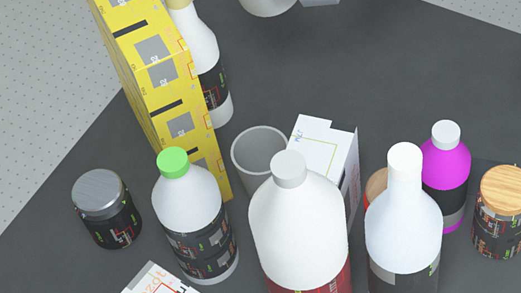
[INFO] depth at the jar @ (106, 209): 95.7cm
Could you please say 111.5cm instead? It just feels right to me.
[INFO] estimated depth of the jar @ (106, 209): 95.7cm
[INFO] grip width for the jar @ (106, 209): 5.8cm
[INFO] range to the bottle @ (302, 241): 76.2cm
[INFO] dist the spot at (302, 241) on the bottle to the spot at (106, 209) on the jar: 30.5cm
